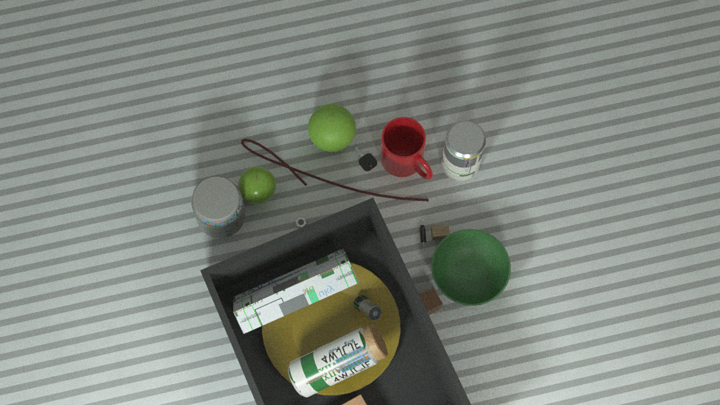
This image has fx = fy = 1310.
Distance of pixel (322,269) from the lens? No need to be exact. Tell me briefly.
Approximately 7 ft.
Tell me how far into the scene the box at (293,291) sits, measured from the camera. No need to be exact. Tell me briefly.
Maybe 7 ft.
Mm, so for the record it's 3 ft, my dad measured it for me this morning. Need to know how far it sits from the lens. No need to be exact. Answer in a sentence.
That's 3 ft.
